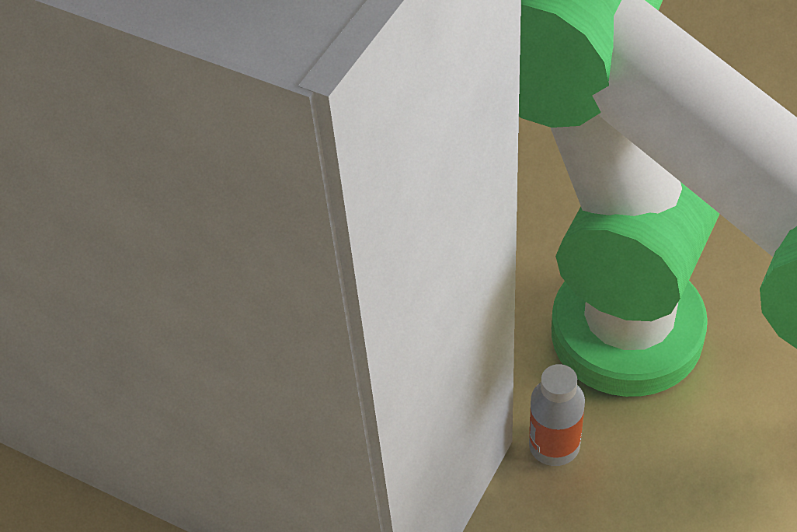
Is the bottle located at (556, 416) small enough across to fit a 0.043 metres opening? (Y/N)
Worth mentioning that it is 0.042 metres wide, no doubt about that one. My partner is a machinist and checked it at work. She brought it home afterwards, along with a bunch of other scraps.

Y.

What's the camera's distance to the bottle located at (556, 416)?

1.006 metres.

